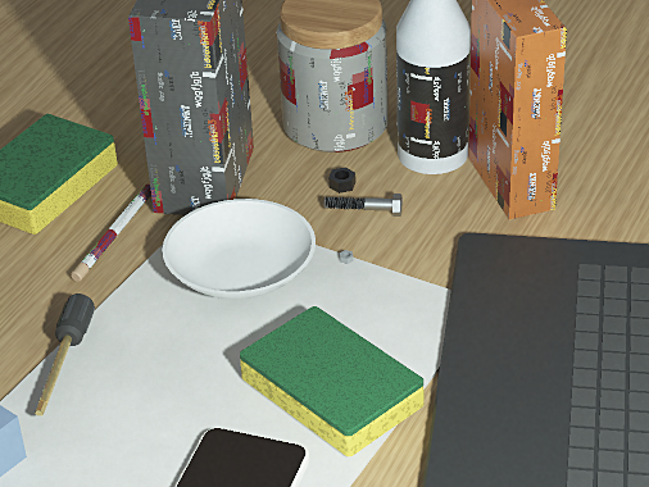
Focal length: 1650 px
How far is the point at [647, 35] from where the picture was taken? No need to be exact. 58 inches.
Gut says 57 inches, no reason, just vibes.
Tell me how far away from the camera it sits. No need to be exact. That's 58 inches.
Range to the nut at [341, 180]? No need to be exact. I'd say 51 inches.
